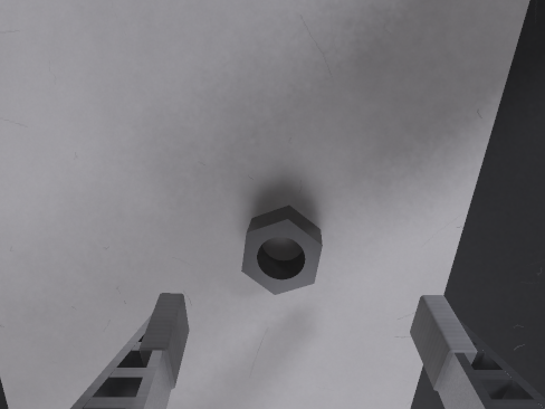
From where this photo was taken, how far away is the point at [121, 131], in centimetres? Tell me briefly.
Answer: Maybe 15.3cm.
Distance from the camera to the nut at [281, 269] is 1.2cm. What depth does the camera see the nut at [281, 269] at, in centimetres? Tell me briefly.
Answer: 1.2cm can't be right. It looks like about 15.9cm.
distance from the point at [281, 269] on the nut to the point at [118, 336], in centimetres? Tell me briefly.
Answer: That's roughly 10.5cm.
